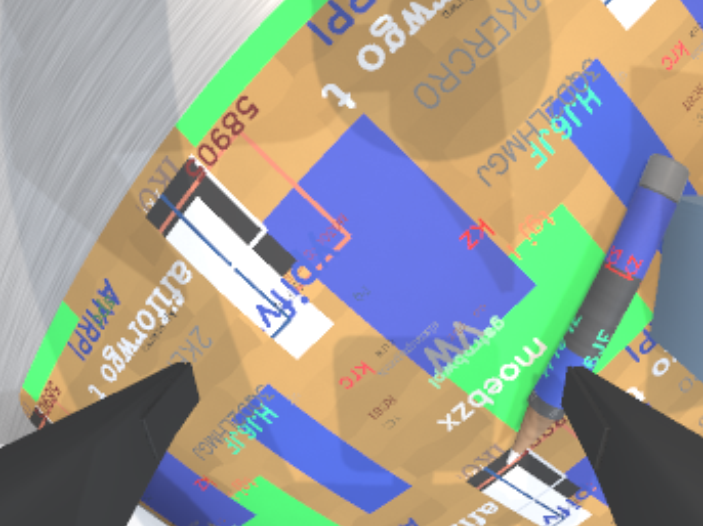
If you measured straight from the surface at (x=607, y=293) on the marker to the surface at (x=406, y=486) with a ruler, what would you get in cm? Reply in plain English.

Measured point to point, the surface at (x=607, y=293) on the marker and the surface at (x=406, y=486) are 10.9 centimeters apart.

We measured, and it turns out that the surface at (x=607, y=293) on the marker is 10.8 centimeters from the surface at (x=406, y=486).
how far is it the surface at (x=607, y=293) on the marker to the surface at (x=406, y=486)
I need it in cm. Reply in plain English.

A straight line from the surface at (x=607, y=293) on the marker to the surface at (x=406, y=486) would be 10.8 centimeters long.

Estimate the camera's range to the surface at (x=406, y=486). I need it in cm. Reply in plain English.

The camera sees the surface at (x=406, y=486) at a depth of 16.4 centimeters.

